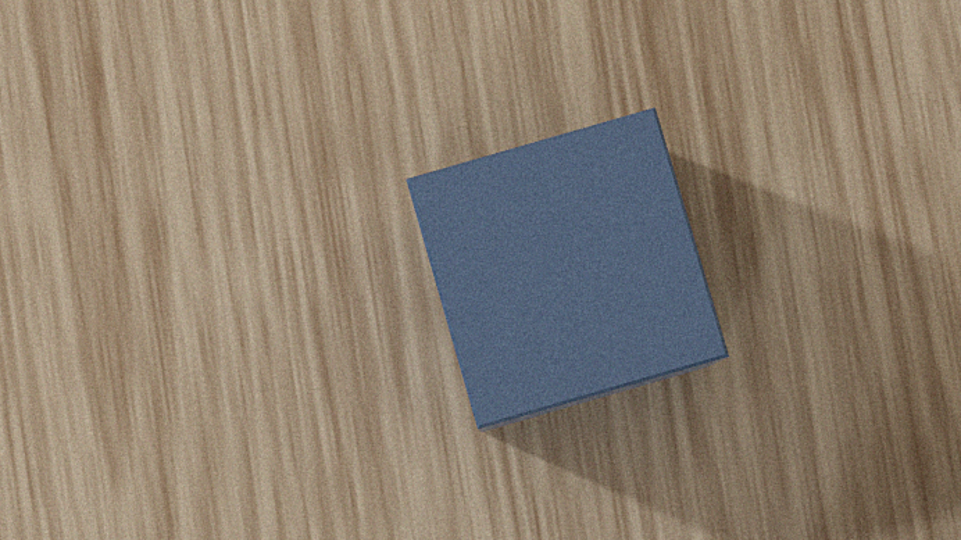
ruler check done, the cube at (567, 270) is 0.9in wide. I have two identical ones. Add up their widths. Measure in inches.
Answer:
1.8in
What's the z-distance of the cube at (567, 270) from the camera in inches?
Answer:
8.2in
